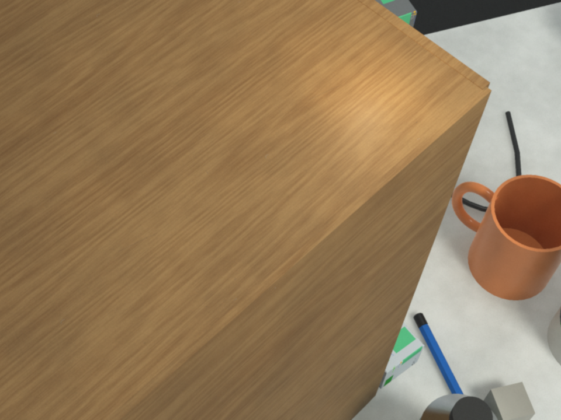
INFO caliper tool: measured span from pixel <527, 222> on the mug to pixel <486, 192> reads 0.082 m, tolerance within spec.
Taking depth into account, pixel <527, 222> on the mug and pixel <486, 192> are 0.082 m apart.
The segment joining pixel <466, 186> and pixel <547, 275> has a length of 0.108 m.
